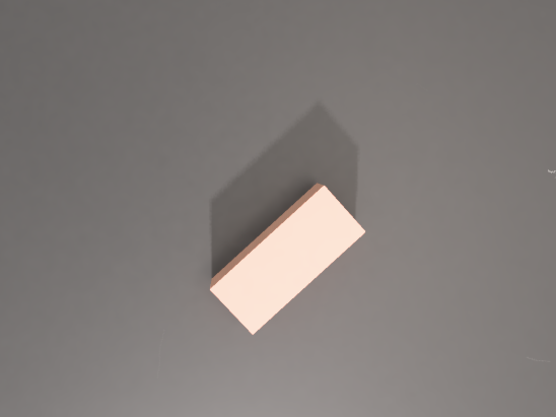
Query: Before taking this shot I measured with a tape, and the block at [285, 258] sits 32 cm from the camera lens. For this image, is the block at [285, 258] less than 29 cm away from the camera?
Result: no
